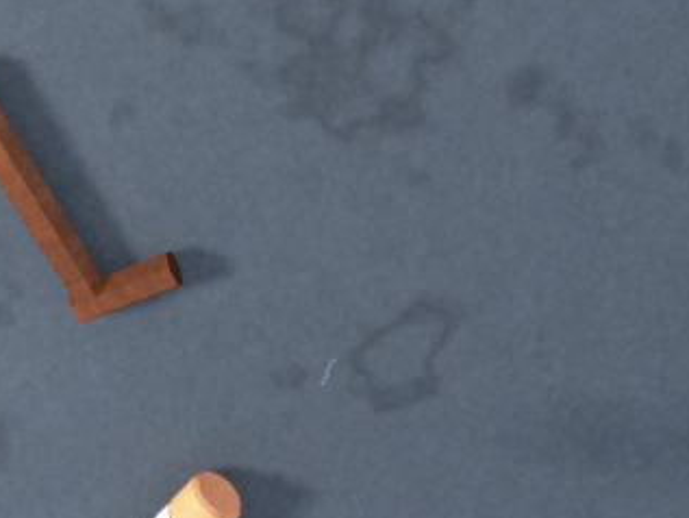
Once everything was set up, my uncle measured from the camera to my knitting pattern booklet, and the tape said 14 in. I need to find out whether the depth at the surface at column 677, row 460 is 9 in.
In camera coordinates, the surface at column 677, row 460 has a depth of 8 in.
